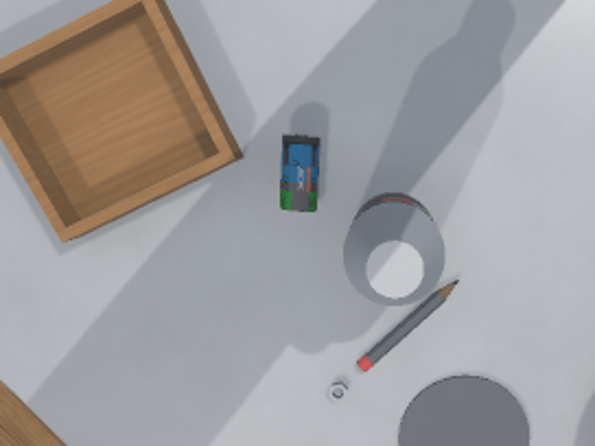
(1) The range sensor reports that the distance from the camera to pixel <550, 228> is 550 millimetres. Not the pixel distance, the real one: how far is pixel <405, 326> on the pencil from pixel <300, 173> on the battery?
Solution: It comes to 138 millimetres.
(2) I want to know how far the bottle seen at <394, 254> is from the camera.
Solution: It's 403 millimetres away.
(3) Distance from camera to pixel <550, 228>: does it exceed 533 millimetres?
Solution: Yes
